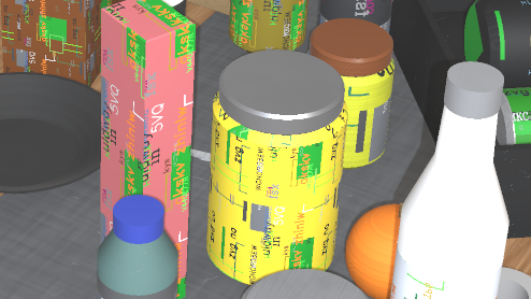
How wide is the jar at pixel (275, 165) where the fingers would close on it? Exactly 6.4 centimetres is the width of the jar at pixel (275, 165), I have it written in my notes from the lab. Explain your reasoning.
True size = 6.4 cm (from the question)
No estimate is needed, so the answer is 6.4 cm.
